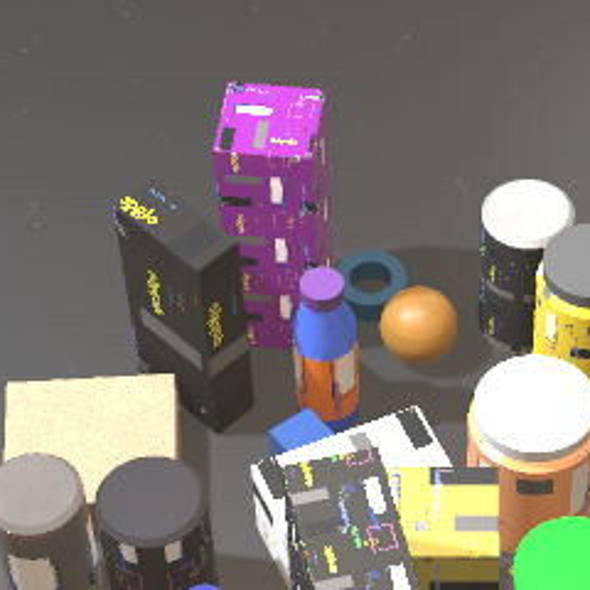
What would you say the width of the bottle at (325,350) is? Measured across, the bottle at (325,350) comes to 4 centimetres.
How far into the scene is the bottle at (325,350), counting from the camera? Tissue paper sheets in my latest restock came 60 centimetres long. The camera sees the bottle at (325,350) at a depth of 159 centimetres.
